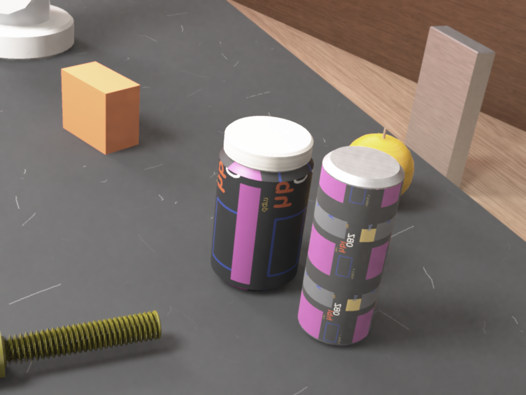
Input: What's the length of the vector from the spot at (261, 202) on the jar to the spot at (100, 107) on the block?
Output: Approx. 26.1 cm
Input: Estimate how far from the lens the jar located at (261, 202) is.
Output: Approx. 52.8 cm
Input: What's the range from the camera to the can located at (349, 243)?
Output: Approx. 48.2 cm
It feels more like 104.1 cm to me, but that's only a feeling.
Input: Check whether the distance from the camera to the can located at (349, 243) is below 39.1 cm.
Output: No
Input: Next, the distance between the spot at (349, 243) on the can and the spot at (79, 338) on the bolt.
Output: Approx. 18.2 cm
